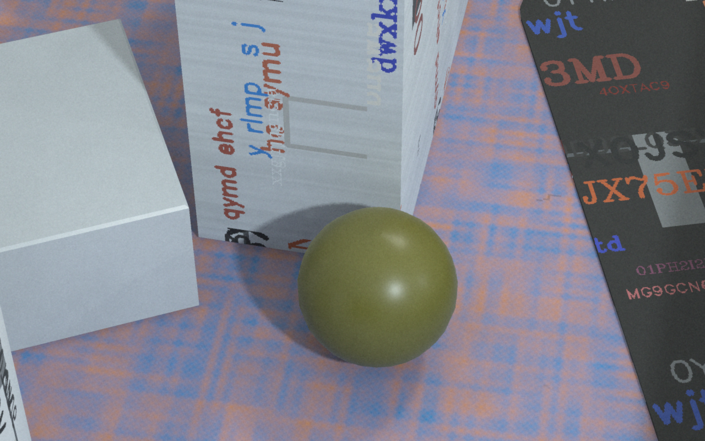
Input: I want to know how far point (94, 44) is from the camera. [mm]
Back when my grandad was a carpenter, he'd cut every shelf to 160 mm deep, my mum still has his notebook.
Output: 514 mm
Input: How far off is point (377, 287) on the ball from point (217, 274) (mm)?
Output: 70 mm
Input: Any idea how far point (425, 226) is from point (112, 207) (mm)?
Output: 83 mm
